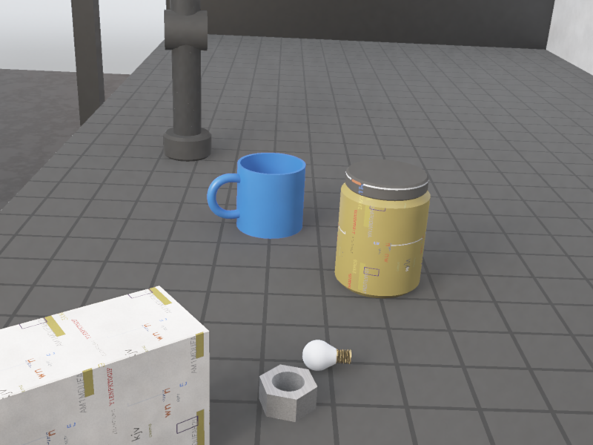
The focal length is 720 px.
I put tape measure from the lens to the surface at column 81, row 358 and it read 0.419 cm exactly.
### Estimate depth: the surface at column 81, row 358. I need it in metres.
It looks closer to 0.419 m, so I'd double-check that 0.419 cm.

